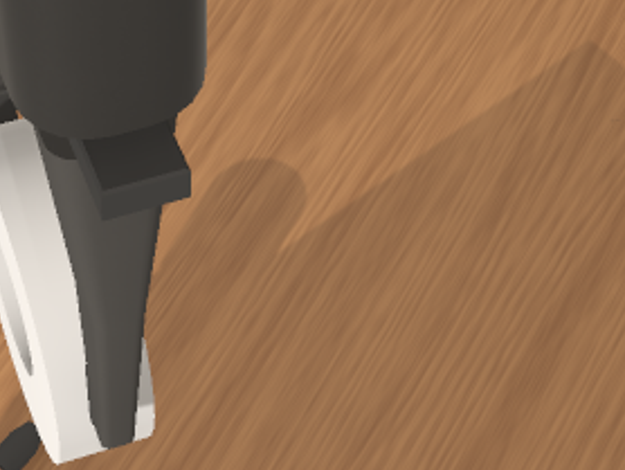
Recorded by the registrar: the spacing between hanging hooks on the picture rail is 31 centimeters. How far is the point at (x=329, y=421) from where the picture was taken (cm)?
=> 60.1 centimeters
